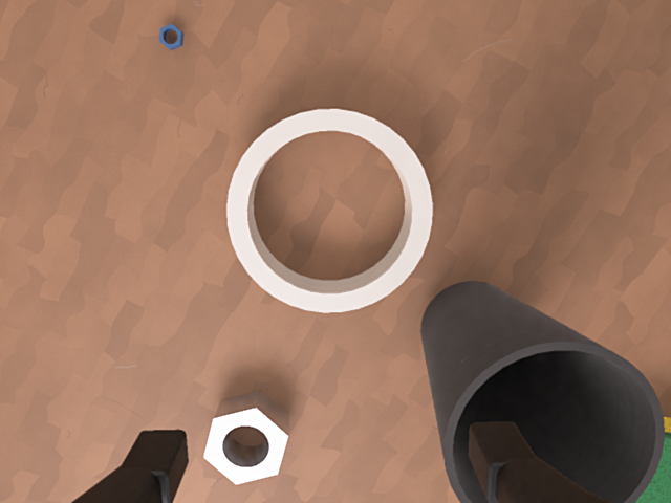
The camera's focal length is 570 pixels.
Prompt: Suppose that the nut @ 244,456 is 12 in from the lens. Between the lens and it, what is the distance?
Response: 12 in

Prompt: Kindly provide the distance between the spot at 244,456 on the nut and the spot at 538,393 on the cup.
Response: 6.1 in

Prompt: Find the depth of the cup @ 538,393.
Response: 10.4 in

